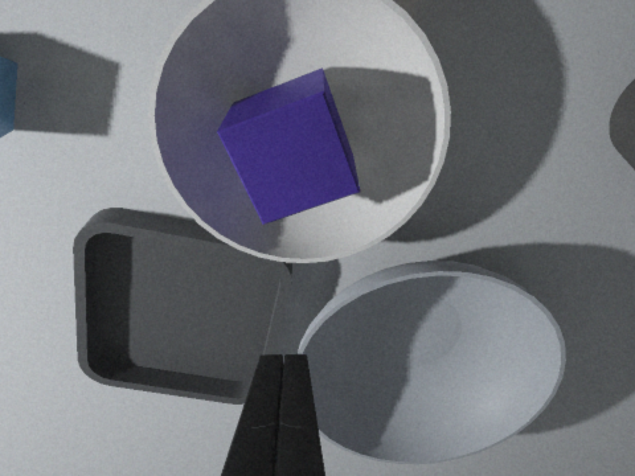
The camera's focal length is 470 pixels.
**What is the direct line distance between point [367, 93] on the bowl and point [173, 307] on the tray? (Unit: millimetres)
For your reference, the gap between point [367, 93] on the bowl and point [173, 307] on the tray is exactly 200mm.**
200

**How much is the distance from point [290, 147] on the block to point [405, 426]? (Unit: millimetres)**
255

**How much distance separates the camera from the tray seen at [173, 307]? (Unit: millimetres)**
339

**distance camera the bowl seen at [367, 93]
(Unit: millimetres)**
261

